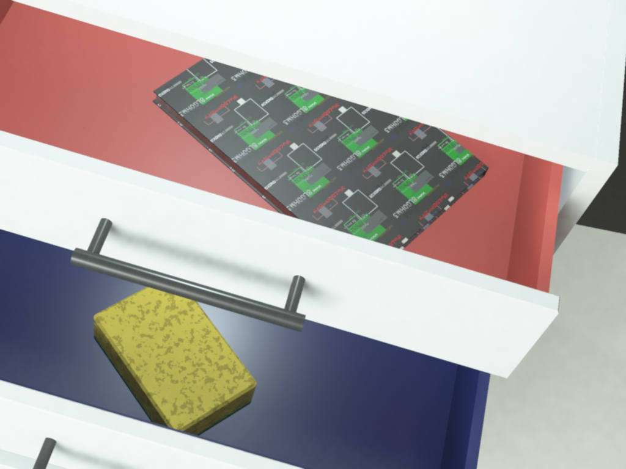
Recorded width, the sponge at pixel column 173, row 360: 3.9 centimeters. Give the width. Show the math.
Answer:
Real span: about 3.9 cm (as stated)
Answer: 3.9 cm
